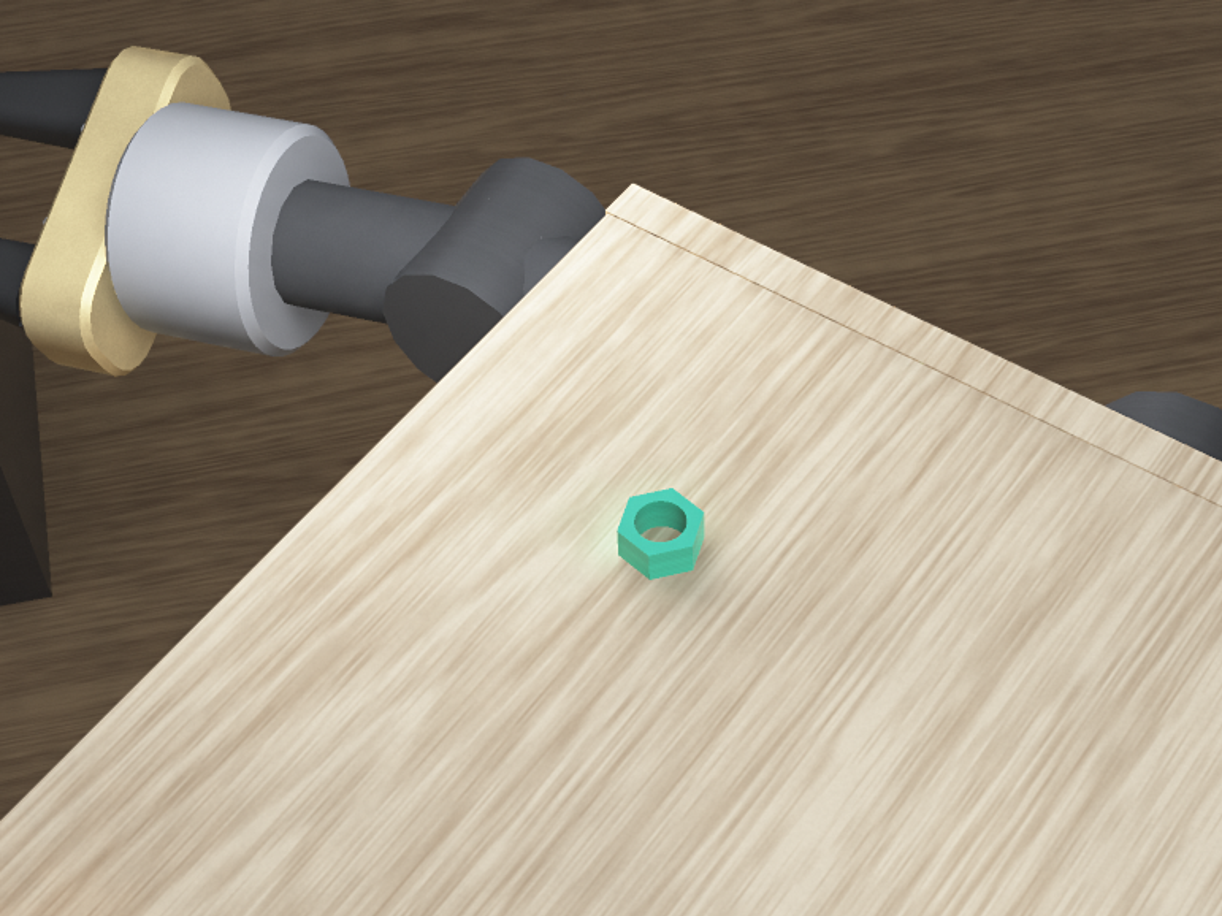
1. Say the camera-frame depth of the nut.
384mm
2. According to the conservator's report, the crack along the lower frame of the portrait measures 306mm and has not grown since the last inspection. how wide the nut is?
14mm
